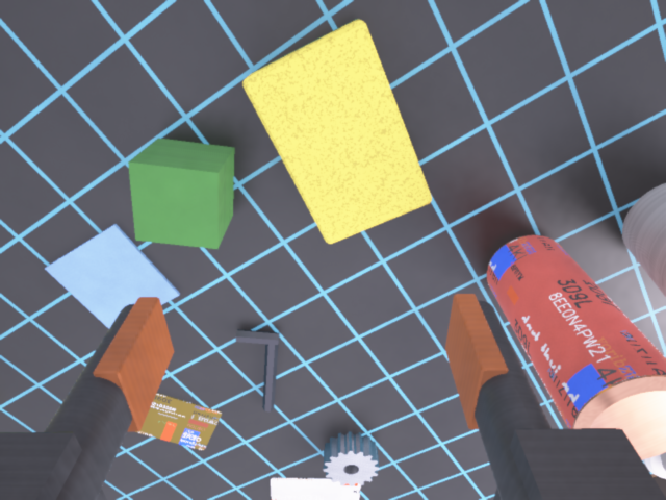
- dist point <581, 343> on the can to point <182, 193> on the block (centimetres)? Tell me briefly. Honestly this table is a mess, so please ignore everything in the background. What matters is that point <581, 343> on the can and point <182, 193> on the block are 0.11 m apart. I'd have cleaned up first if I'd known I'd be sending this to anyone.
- I get 11 cm.
